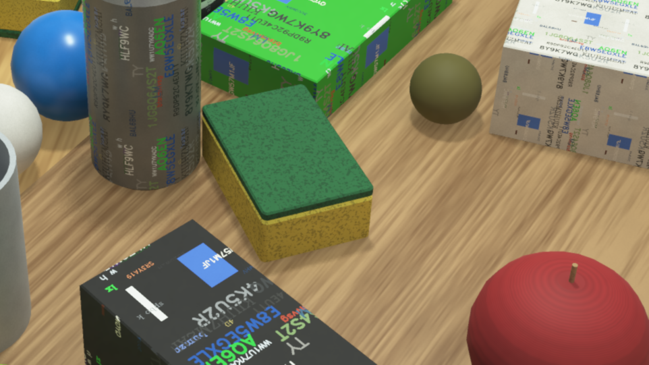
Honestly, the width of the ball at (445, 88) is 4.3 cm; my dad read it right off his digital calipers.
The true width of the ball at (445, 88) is 4.3 cm.
